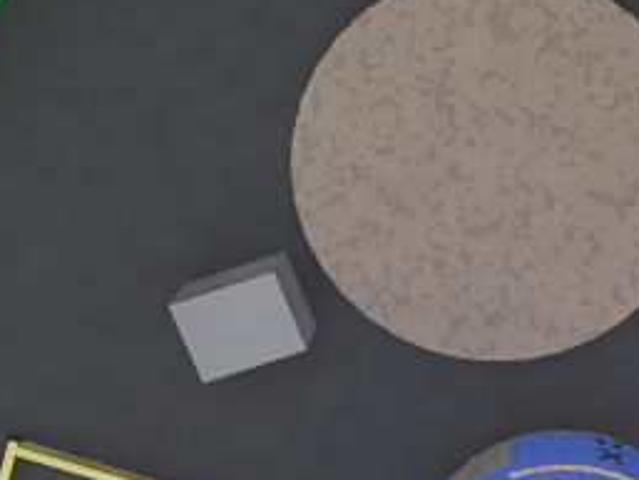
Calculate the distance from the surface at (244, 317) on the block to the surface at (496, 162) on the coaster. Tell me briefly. About 7 cm.
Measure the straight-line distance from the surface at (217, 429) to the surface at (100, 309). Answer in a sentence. It comes to 4.2 cm.
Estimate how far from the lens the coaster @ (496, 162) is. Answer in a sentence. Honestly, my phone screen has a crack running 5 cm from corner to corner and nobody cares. I'd estimate 28.8 cm.
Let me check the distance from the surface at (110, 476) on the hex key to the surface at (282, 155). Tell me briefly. 9.6 cm
